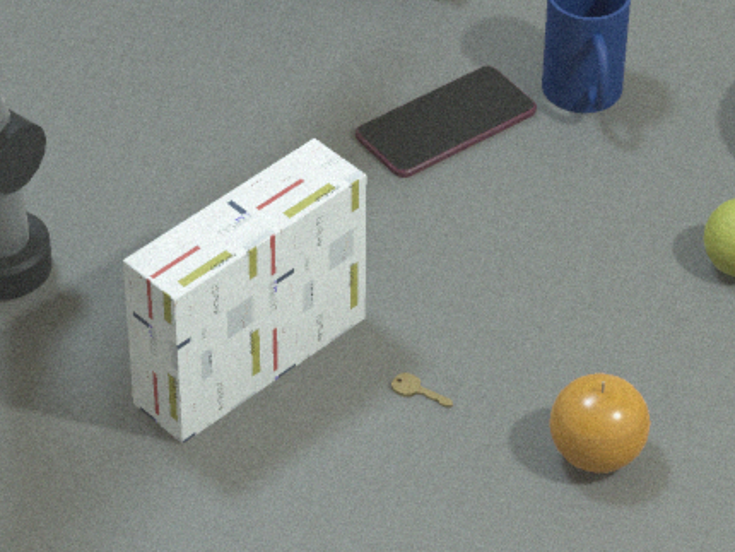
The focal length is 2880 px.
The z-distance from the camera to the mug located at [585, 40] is 238 centimeters.
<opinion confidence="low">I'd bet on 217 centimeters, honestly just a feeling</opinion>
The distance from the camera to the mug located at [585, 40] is 238 centimeters.
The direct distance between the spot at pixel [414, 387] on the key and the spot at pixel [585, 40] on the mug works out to 36 centimeters.
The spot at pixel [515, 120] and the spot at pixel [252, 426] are 40 centimeters apart.
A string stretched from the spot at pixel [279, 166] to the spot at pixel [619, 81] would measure 40 centimeters.
